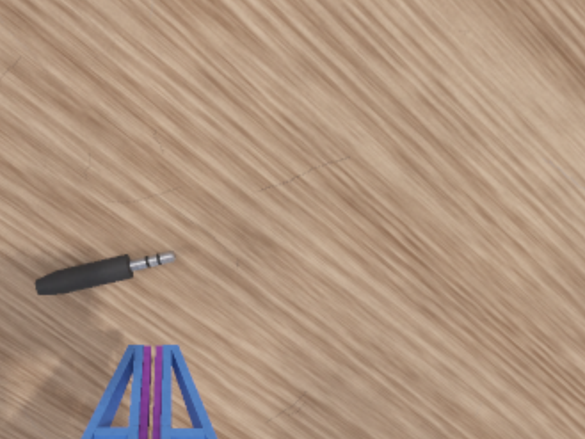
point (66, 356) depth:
0.224 m
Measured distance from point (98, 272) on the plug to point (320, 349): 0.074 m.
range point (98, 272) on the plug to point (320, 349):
0.074 m
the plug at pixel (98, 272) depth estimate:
0.188 m
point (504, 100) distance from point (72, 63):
0.108 m
